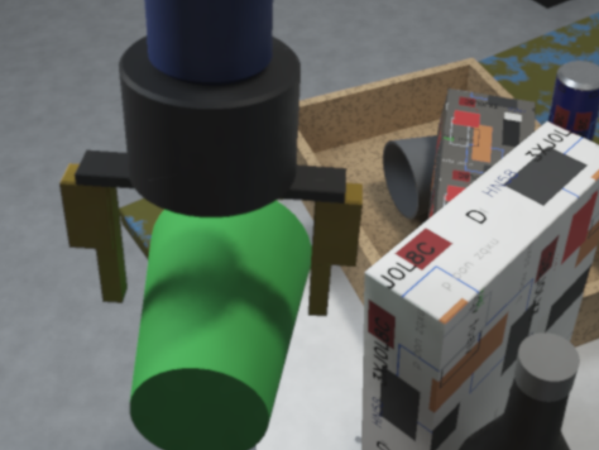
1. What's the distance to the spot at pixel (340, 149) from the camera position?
102 cm.
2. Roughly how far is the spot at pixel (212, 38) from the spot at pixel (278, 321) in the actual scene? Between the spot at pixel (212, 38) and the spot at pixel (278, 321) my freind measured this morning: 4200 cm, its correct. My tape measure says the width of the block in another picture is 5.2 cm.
4200 cm can't be right. It looks like about 14.8 cm.
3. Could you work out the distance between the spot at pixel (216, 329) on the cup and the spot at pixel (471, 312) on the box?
15.5 cm.
